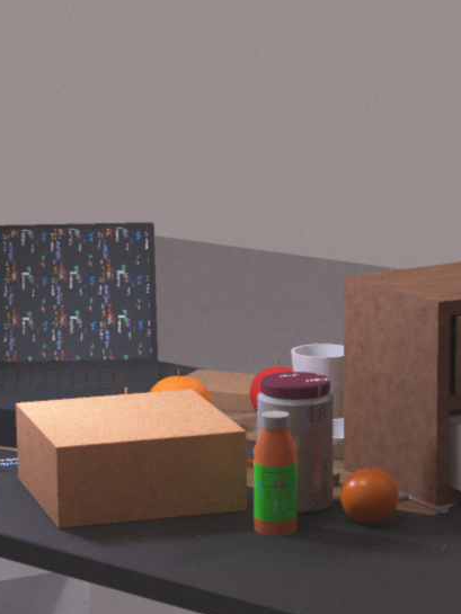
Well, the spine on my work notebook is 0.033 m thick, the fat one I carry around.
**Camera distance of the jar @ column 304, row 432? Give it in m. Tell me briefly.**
Around 2.45 m.

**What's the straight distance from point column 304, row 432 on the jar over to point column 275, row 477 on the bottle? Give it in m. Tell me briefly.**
Roughly 0.08 m in a straight line.

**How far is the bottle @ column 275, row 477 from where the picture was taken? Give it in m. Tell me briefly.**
It's roughly 2.39 m from the lens.

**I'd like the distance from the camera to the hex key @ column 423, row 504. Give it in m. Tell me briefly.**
The hex key @ column 423, row 504 sits about 2.5 m away.

